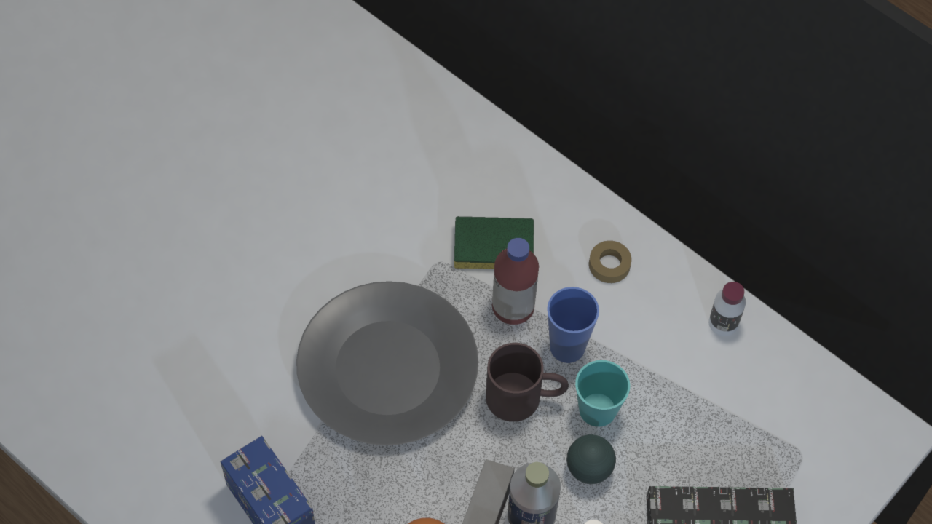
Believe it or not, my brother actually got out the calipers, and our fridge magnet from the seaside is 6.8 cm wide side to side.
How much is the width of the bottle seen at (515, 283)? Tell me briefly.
The physical width of the bottle seen at (515, 283) comes out to 6 cm.
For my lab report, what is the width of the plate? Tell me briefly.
In reality, the plate is 25 cm wide.
